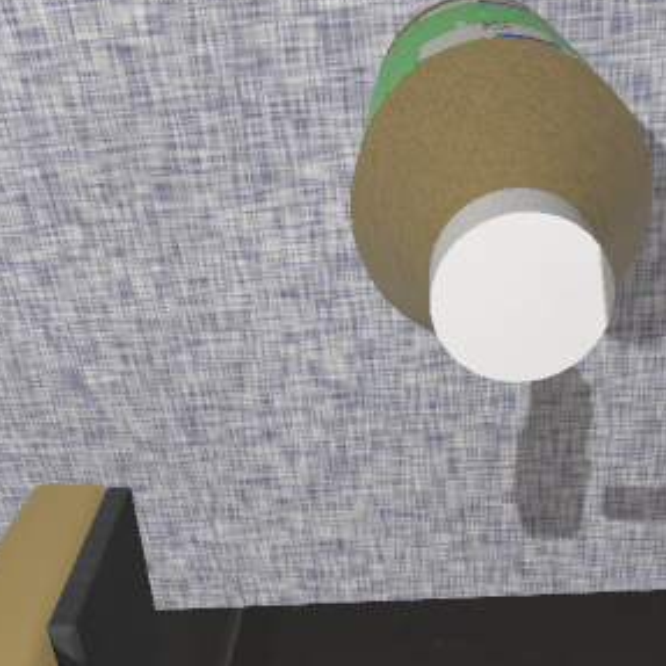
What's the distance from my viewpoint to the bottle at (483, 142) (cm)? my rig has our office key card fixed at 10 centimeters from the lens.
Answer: Roughly 16.2 cm from the viewpoint.
